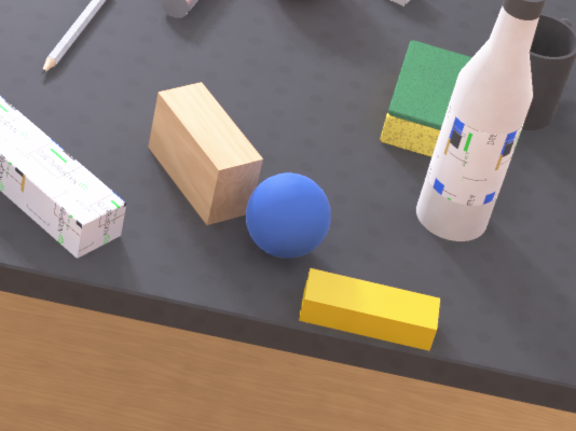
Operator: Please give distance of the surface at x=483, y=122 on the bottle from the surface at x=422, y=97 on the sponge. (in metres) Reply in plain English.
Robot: The distance from the surface at x=483, y=122 on the bottle to the surface at x=422, y=97 on the sponge is 0.16 m.
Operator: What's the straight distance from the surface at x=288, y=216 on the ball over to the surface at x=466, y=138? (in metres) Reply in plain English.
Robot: The straight-line distance between the surface at x=288, y=216 on the ball and the surface at x=466, y=138 is 0.15 m.
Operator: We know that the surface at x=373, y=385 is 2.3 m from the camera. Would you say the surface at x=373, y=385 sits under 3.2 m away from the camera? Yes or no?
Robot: yes
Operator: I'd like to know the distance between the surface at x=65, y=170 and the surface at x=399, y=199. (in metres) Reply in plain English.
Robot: The vector from the surface at x=65, y=170 to the surface at x=399, y=199 has a length of 0.29 m.
